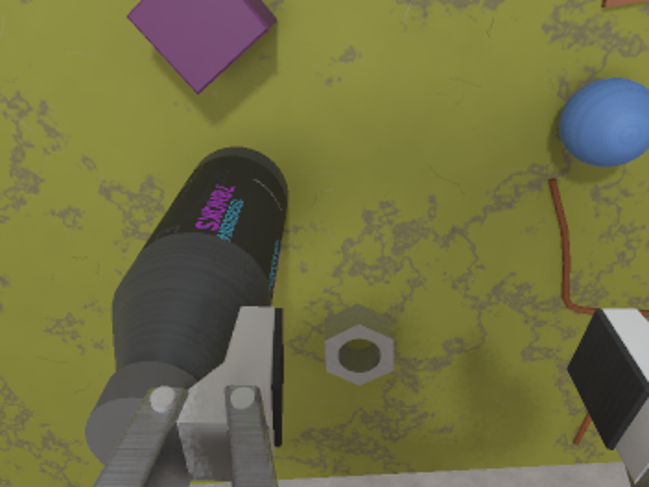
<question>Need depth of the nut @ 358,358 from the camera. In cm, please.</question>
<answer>31.6</answer>
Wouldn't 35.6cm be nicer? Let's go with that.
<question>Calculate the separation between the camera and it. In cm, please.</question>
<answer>31.6</answer>
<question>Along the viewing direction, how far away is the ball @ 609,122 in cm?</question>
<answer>21.9</answer>
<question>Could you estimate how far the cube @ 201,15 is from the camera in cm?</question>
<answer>19.5</answer>
